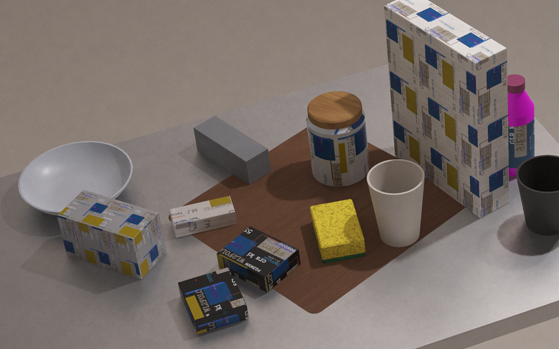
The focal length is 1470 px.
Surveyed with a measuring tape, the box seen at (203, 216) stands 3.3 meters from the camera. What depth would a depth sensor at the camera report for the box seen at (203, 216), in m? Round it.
3.3 meters

